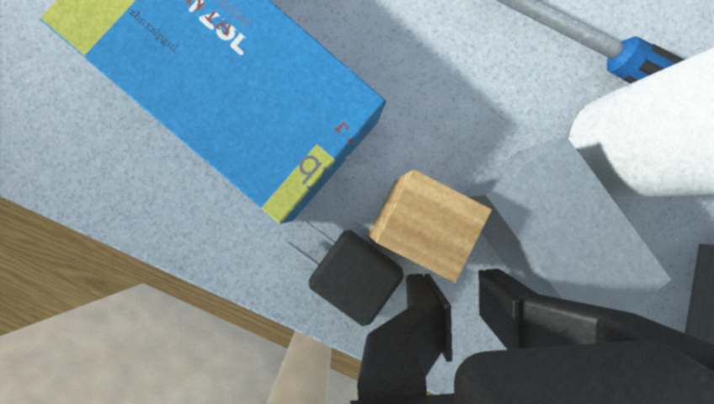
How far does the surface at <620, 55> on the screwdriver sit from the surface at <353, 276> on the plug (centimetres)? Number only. 16.6
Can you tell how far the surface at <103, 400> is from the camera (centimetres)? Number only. 48.3
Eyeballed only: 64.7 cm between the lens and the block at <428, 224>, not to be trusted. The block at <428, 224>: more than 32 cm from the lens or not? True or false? false
